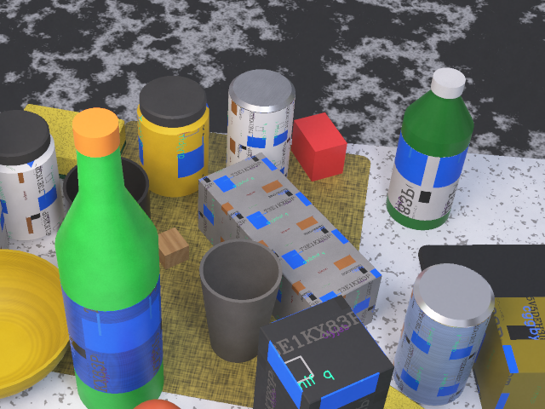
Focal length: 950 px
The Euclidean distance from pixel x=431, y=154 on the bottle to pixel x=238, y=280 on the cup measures 9 inches.
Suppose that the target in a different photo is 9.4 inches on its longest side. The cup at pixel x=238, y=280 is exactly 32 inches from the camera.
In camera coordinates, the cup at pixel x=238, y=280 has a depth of 32 inches.
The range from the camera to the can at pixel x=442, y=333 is 29 inches.
